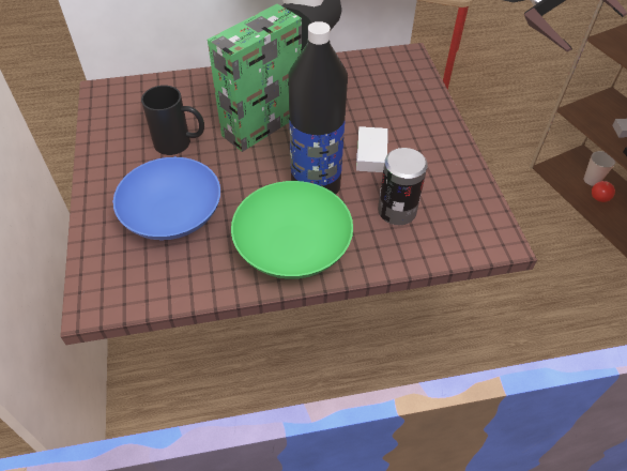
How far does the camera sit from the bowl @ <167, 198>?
Approximately 102.4 cm.
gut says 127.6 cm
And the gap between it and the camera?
Approximately 102.4 cm.
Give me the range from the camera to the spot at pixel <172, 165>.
Approximately 103.1 cm.
